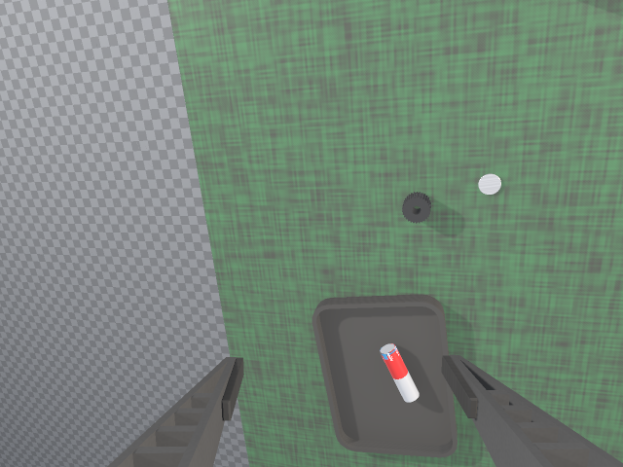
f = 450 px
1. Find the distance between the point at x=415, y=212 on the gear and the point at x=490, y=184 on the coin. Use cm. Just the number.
7
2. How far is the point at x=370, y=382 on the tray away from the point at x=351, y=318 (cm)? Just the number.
8.5
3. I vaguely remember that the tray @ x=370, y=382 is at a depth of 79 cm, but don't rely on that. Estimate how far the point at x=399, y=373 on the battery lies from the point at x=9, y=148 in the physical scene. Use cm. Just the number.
136.2
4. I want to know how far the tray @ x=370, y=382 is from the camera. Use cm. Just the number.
51.6
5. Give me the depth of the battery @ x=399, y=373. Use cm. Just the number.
47.9
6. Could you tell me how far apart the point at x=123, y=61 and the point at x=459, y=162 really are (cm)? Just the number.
101.7
